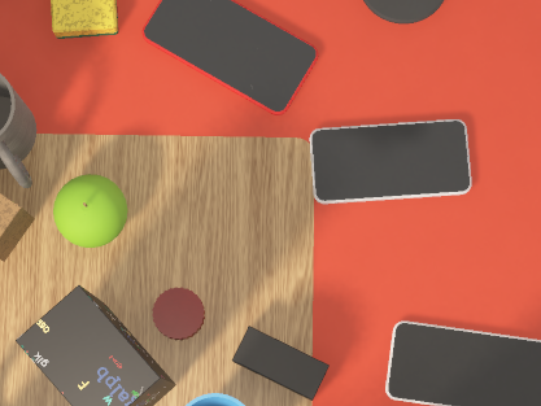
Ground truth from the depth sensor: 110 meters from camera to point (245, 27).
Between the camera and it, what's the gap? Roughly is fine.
That 110 meters doesn't fit this picture. I'd estimate 1.3 meters.
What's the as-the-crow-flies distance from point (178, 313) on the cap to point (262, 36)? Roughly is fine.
Straight line: 0.3 meters.
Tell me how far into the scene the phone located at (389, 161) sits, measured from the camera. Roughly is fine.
The camera is 1.3 meters from the phone located at (389, 161).
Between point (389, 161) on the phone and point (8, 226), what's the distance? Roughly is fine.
Around 0.3 meters, point to point.
